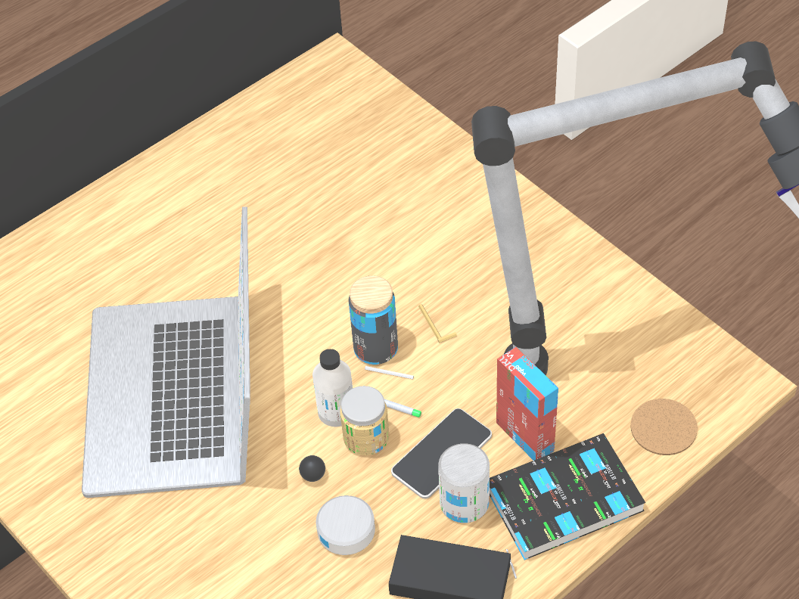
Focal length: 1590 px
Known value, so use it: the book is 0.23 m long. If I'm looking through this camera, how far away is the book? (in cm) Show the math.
True span = 23.0 cm (your figure)
Edge pixels: (503, 520), (625, 470)
Apparent span = √((625 - 503)² + (520 - 470)²) = 132 px
Distance = focal length × true span / apparent span = 1590 × 23.0 / 132 = 277.0 cm
